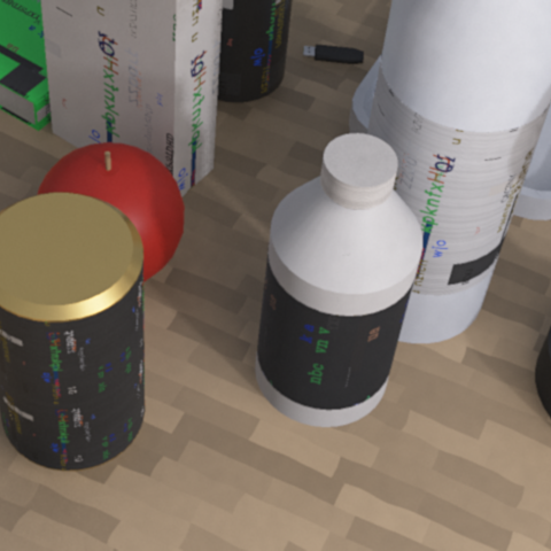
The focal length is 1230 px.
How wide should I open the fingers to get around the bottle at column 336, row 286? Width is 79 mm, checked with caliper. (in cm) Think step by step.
Real size = 7.9 cm (from the question)
Answer: 7.9 cm
